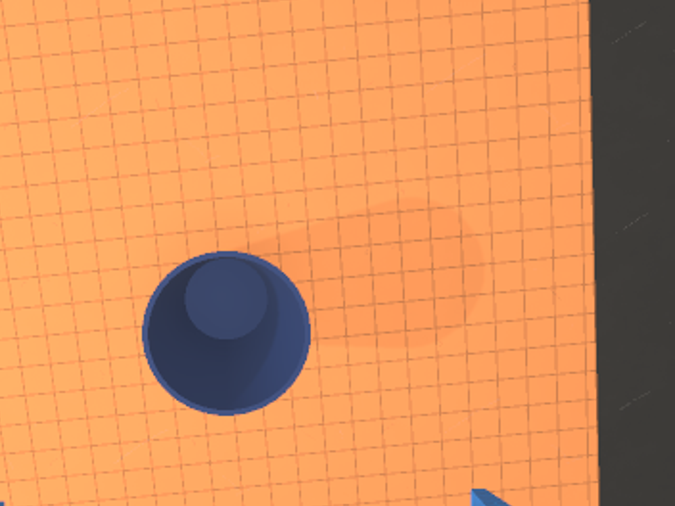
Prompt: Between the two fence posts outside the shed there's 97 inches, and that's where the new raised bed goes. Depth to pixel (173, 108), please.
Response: 15.5 inches

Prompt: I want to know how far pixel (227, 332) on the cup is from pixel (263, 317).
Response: 1 inch

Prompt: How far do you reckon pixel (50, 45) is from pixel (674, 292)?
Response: 52.9 inches

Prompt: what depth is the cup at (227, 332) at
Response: 16.2 inches

